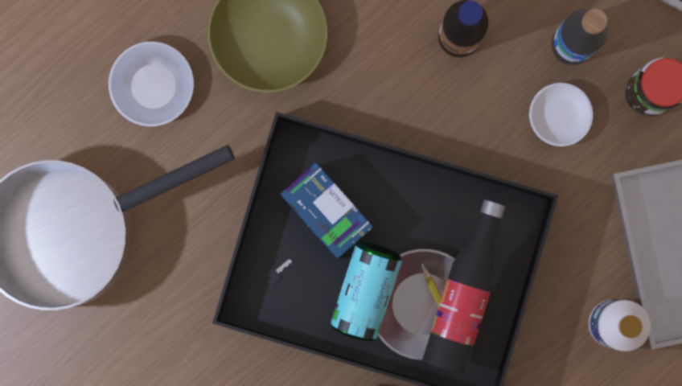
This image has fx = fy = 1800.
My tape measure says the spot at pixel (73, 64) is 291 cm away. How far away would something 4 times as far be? 1164 cm
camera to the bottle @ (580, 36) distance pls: 271 cm
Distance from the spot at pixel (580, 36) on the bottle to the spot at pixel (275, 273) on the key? 62 cm
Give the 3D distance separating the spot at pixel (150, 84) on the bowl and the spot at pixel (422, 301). 56 cm
